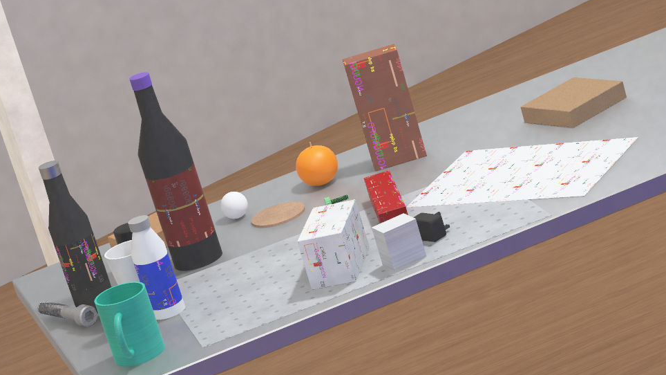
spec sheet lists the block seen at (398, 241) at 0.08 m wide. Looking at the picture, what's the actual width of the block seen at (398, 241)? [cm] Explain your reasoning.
Actual size = 8.0 cm, as given
No estimate is needed, so the answer is 8.0 cm.
